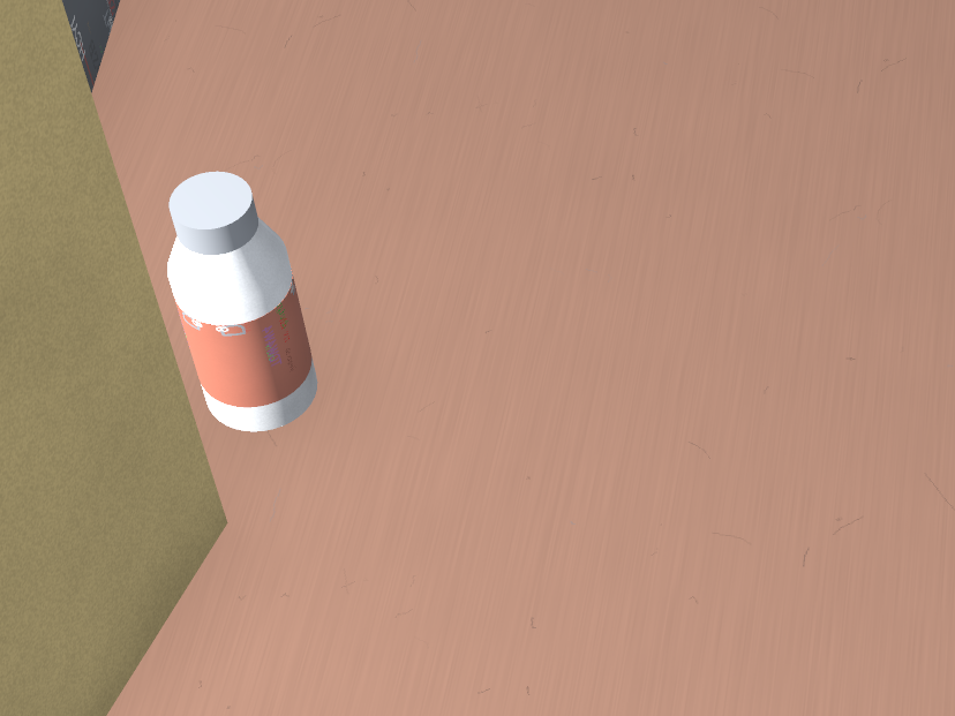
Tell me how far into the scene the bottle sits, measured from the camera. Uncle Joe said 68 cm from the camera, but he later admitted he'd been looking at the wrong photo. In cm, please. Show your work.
Real size ≈ 4.3 cm
Opposite edges: (180, 315), (294, 287)
Size in pixels = √((294 − 180)² + (315 − 287)²) = 117 px
Focal length ≈ 2030 px
Depth = focal length × real size / size in pixels = 2030 × 4.3 / 117 = 74.6 cm
